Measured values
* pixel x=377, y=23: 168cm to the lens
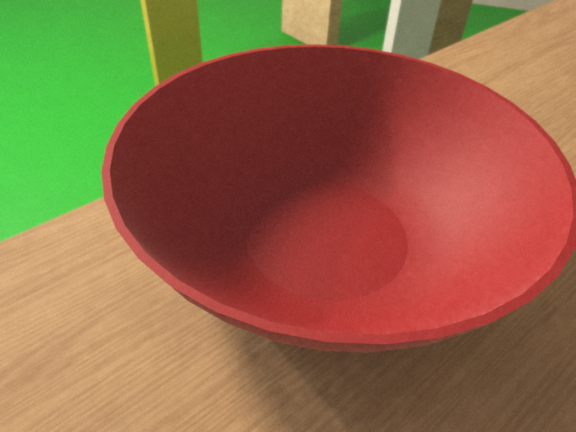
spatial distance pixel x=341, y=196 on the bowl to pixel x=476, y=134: 5cm
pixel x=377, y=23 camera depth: 168cm
